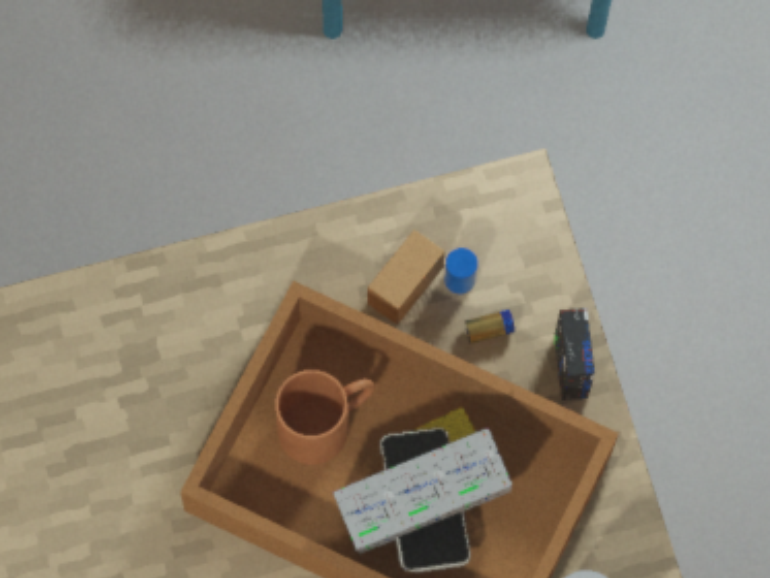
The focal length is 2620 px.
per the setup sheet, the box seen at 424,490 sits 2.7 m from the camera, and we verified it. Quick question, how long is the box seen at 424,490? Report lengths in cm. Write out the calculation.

Distance from the camera ≈ 270.0 cm (your figure)
Edges: (345, 523), (500, 459)
Apparent size = sqrt((500 - 345)^2 + (523 - 459)^2) = 168 px
Actual size = distance from the camera * apparent size / focal length = 270.0 * 168 / 2620 = 17.3 cm
